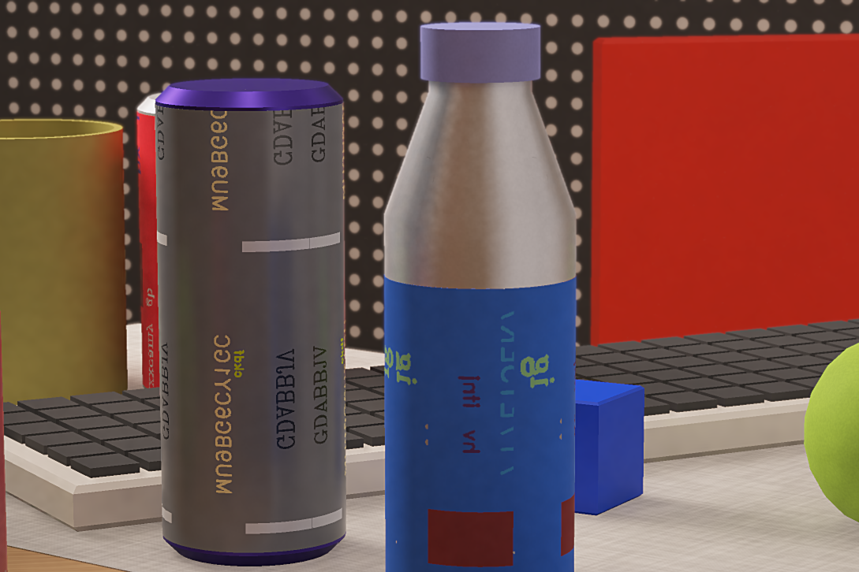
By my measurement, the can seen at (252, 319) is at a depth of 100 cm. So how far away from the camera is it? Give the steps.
Distance from the camera = 100.0 cm (from the question)
There's nothing to calculate: the depth is 100.0 cm.
